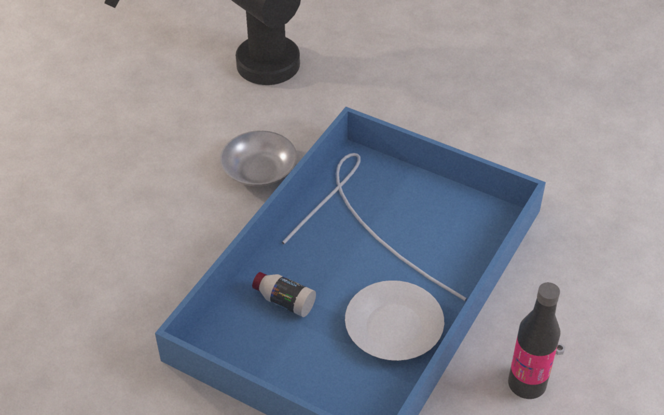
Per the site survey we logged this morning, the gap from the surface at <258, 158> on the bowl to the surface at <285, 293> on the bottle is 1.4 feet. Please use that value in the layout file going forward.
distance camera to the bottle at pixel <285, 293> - 6.6 feet
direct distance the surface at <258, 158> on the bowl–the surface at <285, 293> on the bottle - 1.4 feet
